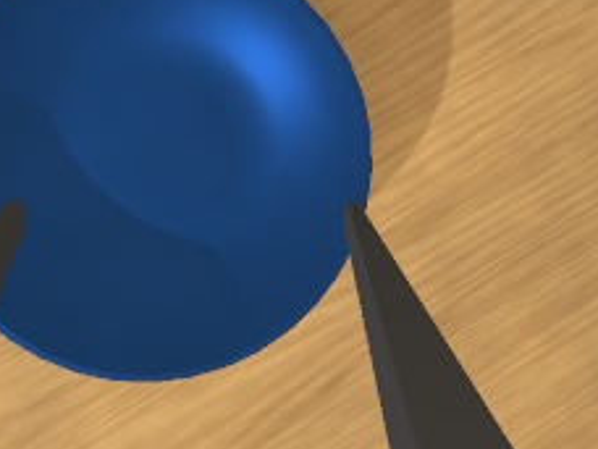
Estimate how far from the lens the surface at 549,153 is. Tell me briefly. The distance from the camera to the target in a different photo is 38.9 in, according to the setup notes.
About 12.9 in.
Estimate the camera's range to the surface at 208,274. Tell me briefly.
Maybe 11.6 in.
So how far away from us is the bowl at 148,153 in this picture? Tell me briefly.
11.1 in, roughly.
